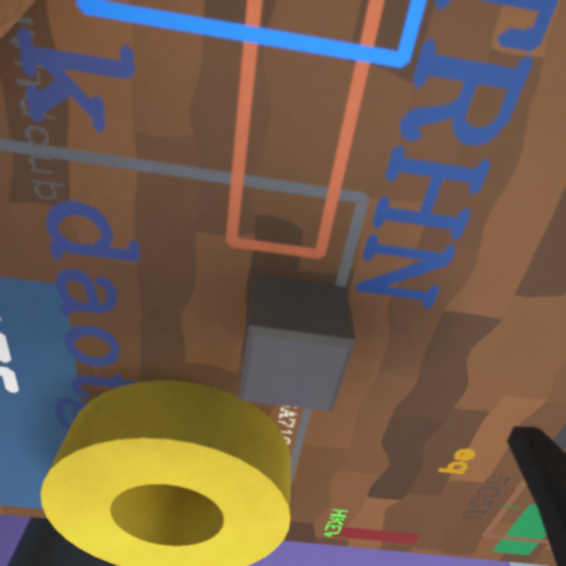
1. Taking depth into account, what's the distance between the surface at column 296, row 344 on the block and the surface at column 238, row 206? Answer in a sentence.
My estimate is 31 mm.
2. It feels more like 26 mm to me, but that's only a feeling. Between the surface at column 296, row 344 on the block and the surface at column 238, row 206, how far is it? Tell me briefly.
Around 31 mm, point to point.
